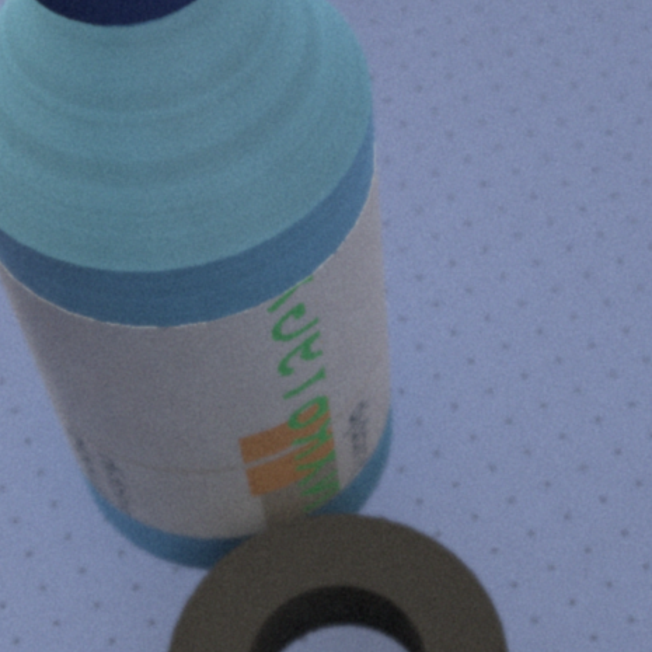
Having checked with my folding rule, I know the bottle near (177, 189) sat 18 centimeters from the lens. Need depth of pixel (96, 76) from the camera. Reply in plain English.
The depth of pixel (96, 76) is 17.6 centimeters.
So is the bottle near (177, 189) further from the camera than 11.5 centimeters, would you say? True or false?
true
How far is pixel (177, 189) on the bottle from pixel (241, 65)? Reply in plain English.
The straight-line distance between pixel (177, 189) on the bottle and pixel (241, 65) is 1.6 centimeters.
